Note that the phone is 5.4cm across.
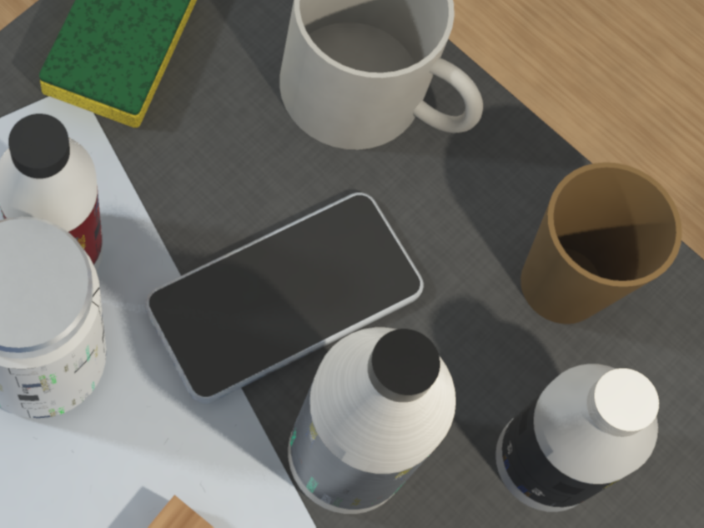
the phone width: 5.4cm
